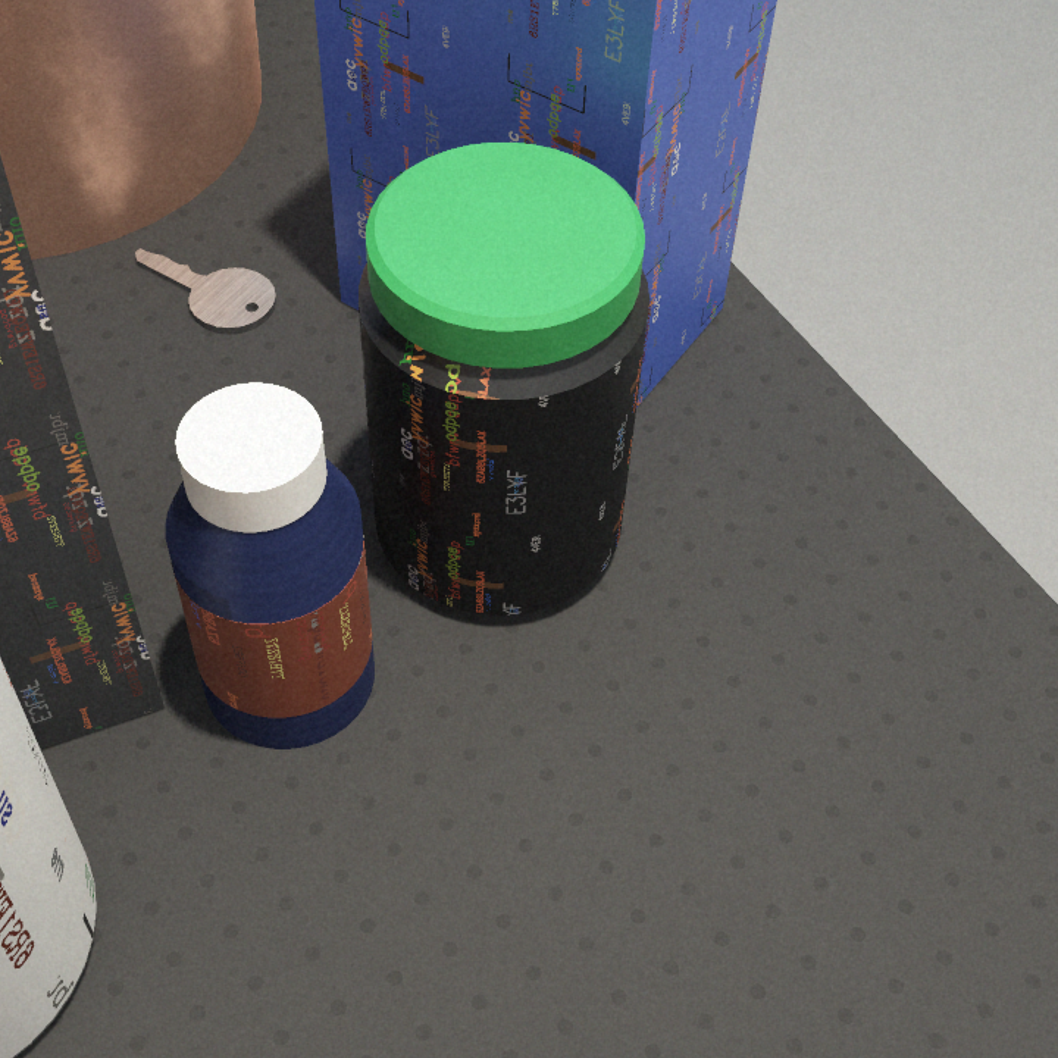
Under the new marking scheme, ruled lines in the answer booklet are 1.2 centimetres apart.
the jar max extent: 11.6 centimetres
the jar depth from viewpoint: 32.7 centimetres
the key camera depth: 46.8 centimetres
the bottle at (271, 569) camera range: 32.1 centimetres
